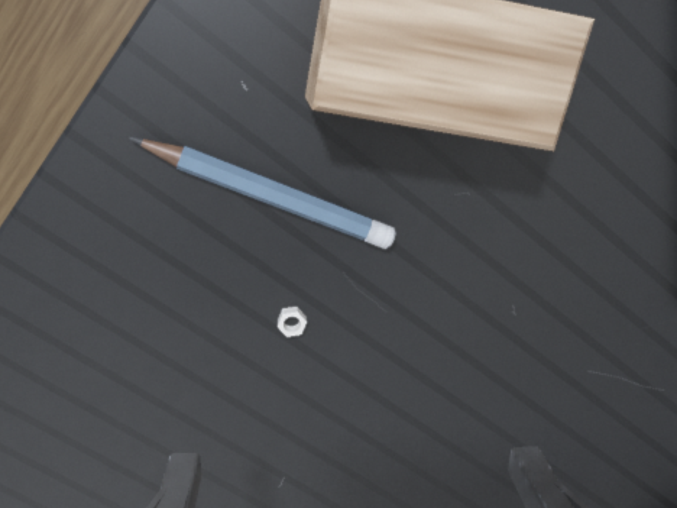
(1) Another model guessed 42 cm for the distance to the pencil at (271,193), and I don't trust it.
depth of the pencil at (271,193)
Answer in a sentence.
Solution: Its depth is about 20.8 cm.
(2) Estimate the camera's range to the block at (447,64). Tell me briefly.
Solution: 17 cm or so.
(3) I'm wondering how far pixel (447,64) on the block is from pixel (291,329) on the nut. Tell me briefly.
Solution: Straight line: 11.4 cm.
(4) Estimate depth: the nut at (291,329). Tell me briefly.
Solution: Close to 23.3 cm.
